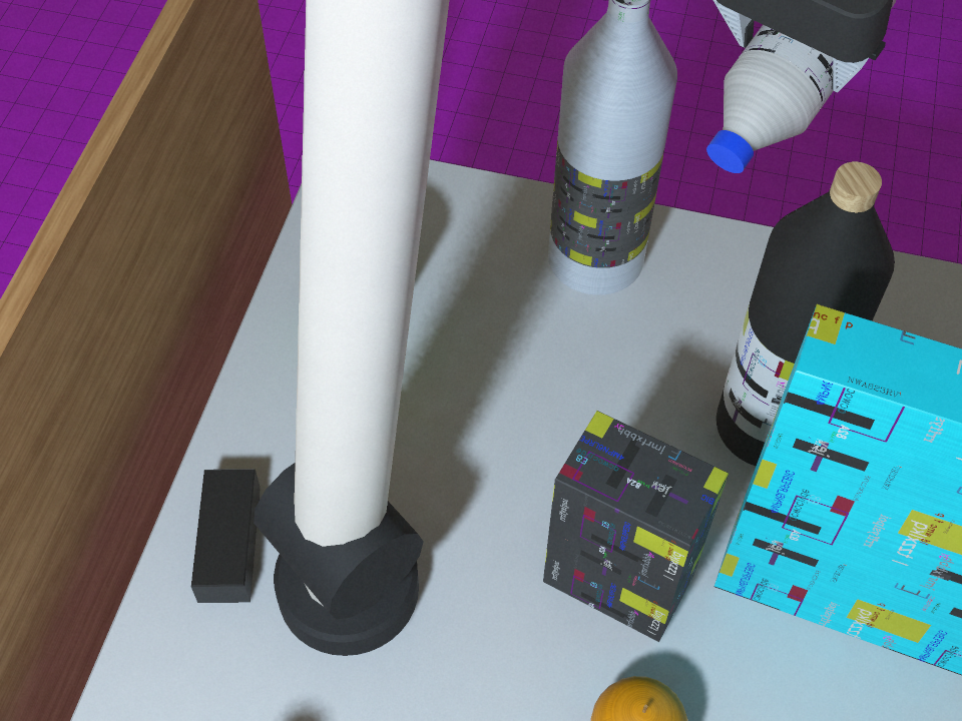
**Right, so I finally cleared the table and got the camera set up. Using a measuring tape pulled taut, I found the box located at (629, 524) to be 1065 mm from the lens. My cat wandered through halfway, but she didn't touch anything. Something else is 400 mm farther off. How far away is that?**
1465 mm

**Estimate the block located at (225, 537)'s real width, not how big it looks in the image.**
52 mm

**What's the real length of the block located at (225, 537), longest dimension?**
124 mm

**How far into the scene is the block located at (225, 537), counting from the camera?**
1220 mm

